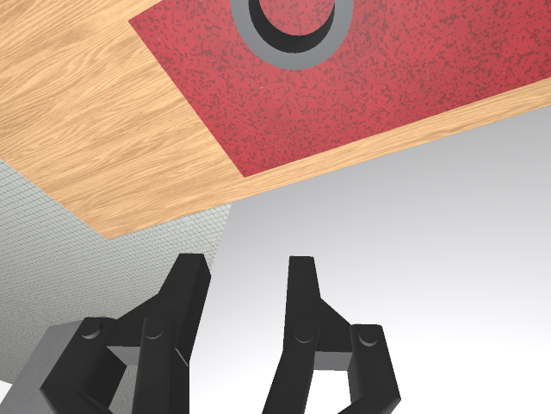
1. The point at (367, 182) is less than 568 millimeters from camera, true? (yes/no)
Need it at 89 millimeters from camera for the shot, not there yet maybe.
No.
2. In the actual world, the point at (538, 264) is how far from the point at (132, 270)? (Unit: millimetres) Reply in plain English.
The vector from the point at (538, 264) to the point at (132, 270) has a length of 1883 millimeters.
